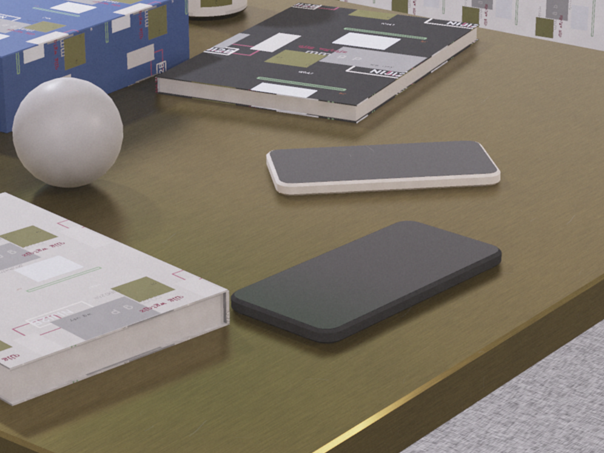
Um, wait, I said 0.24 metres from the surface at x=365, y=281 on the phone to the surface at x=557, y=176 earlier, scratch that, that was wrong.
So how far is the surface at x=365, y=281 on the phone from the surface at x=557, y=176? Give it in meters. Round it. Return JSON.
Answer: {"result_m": 0.23}
